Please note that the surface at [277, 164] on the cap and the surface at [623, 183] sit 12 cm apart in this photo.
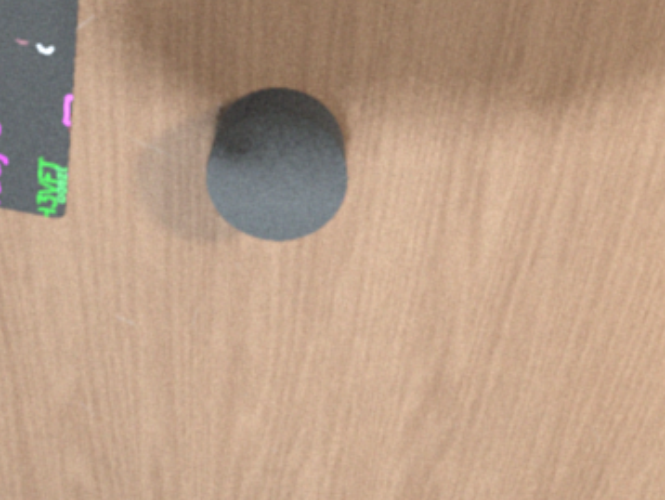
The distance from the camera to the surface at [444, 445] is 32 cm.
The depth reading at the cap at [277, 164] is 23 cm.
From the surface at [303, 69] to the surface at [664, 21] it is 11 cm.
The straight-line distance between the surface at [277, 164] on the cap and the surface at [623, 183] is 12 cm.
